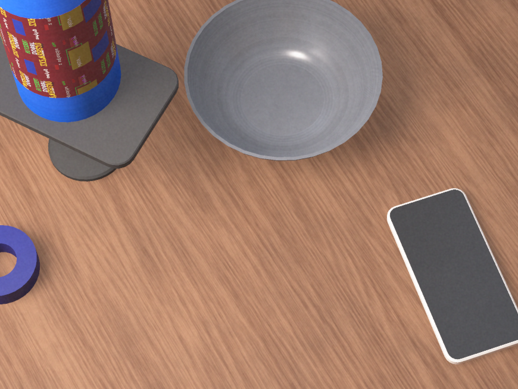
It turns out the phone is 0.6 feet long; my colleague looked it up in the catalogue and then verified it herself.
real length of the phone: 0.6 feet
